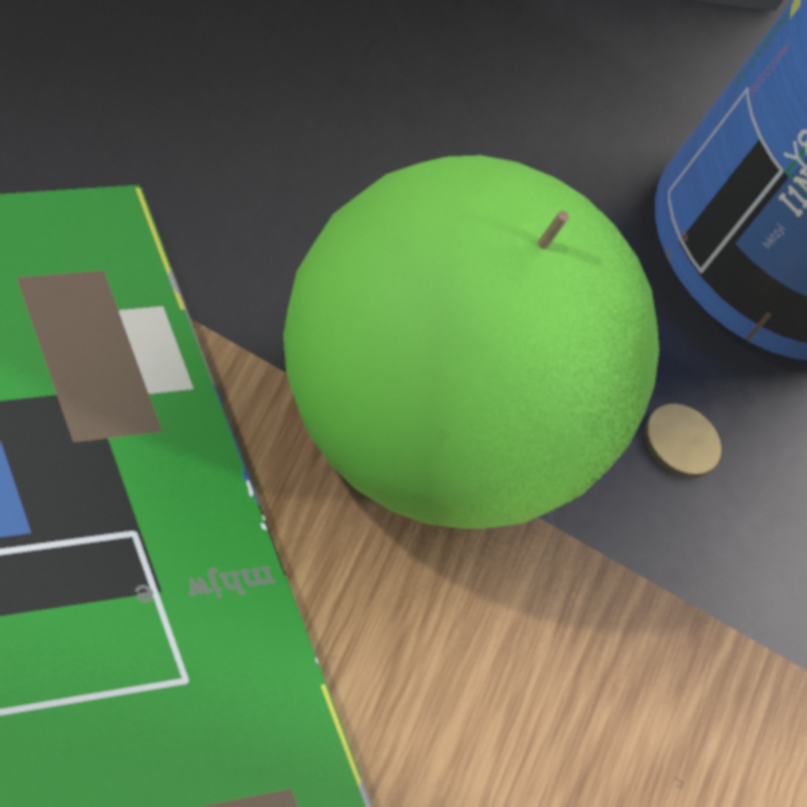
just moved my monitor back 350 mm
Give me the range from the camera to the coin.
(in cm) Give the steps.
Real size ~ 1.9 cm
Endpoints: (654, 412), (711, 469)
Size in the image = sqrt((711 - 654)**2 + (469 - 412)**2) = 81 px
Focal length ~ 2870 px
Depth = focal length * real size / size in the image = 2870 * 1.9 / 81 = 67.3 cm
